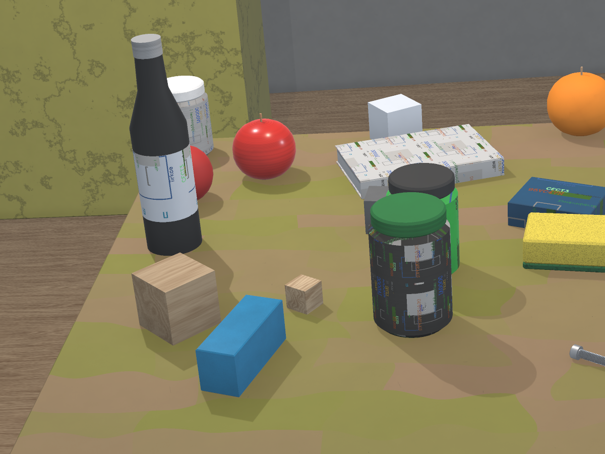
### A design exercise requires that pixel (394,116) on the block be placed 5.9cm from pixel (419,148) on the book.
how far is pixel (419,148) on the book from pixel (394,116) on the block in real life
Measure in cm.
6.7

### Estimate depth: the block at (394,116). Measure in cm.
147.1

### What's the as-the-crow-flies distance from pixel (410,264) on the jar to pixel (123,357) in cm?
27.7

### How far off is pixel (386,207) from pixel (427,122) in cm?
296.7

